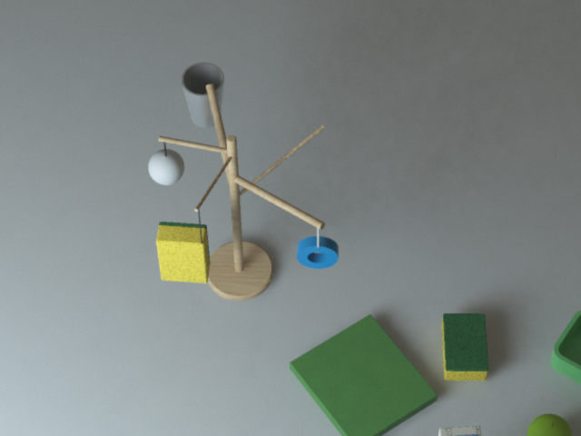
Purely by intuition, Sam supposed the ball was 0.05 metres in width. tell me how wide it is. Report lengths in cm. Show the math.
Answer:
Depth ≈ 258.7 cm
Endpoints: (148, 167), (183, 167)
Span in pixels = 183 - 148 = 35 px
Focal length ≈ 1660 px
Physical span = depth × span in pixels / focal length = 258.7 × 35 / 1660 = 5.5 cm
